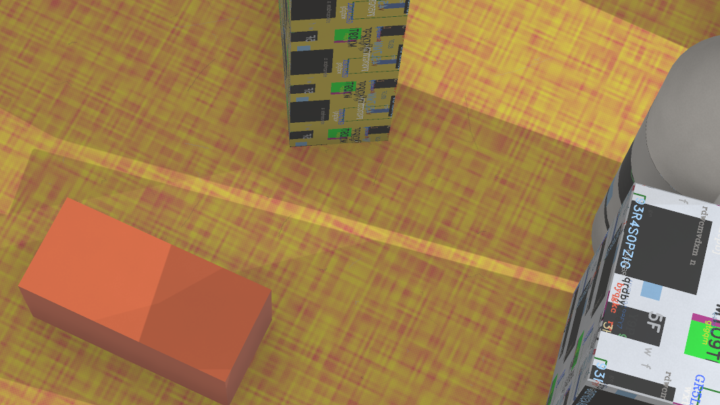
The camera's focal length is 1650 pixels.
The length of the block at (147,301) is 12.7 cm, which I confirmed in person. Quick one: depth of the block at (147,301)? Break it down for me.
True size ≈ 12.7 cm (as stated)
Edge pixels: (38, 249), (255, 351)
Size in the image = √((255 - 38)² + (351 - 249)²) = 240 px
Depth = focal length × true size / size in the image = 1650 × 12.7 / 240 = 87.3 cm
